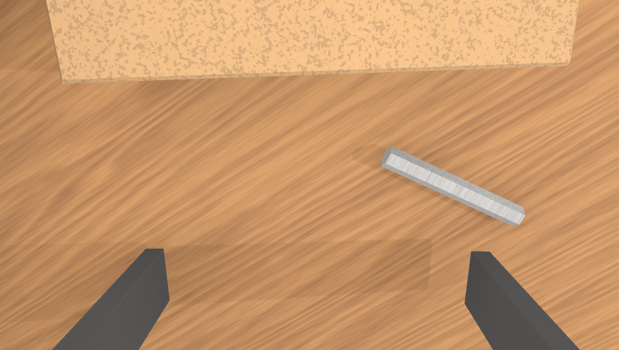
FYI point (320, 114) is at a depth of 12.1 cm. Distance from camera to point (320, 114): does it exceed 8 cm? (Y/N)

Y

